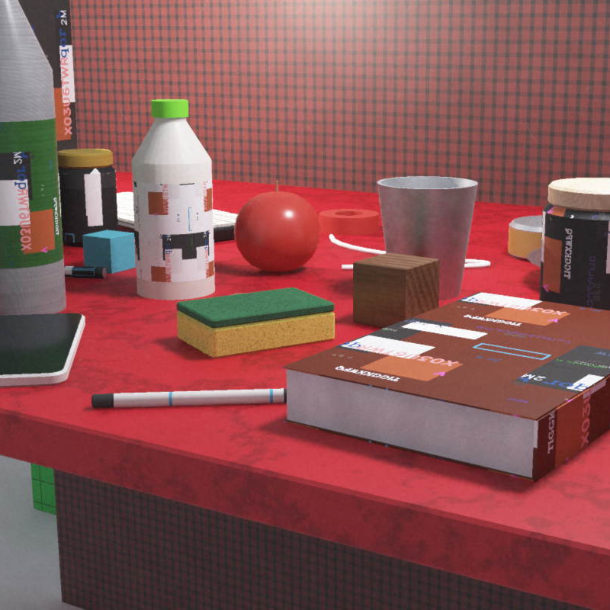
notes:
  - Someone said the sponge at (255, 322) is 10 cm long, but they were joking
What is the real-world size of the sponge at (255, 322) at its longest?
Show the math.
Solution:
Depth ≈ 81.1 cm
Edges: (178, 332), (333, 312)
Size in the image = √((333 − 178)² + (332 − 312)²) = 156 px
Focal length ≈ 1150 px
True size = depth × size in the image ÷ focal length = 81.1 × 156 ÷ 1150 = 11.0 cm
